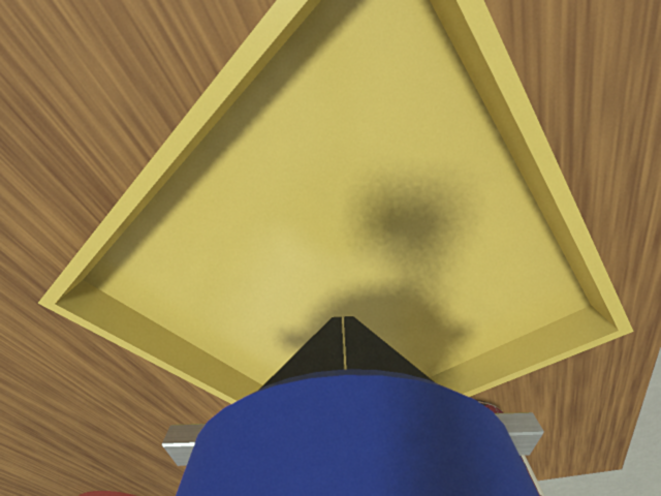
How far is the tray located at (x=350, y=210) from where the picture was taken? Approx. 12.7 centimeters.
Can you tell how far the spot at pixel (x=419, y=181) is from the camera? Approx. 12 centimeters.
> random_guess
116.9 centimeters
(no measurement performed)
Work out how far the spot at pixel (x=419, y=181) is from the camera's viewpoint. Approx. 12 centimeters.
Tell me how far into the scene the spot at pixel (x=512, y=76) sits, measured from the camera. Approx. 8.4 centimeters.
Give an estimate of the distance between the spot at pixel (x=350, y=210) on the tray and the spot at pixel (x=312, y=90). Approx. 4.9 centimeters.
